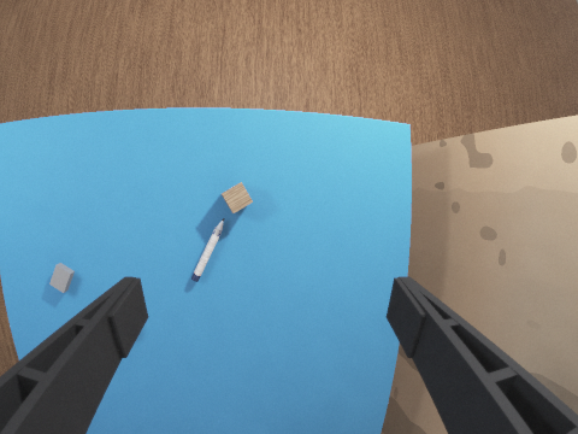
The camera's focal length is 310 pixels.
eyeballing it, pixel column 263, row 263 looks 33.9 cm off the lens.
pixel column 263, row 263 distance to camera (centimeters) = 43.4
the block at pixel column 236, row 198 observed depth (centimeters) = 38.9
